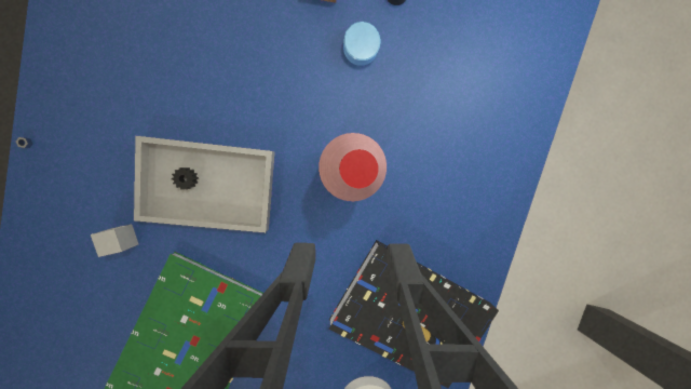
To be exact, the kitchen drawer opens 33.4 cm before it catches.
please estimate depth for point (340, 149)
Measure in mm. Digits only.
232
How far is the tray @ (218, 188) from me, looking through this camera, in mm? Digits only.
374
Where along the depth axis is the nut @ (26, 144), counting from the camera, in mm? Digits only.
349
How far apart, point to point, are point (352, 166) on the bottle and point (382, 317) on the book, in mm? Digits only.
282
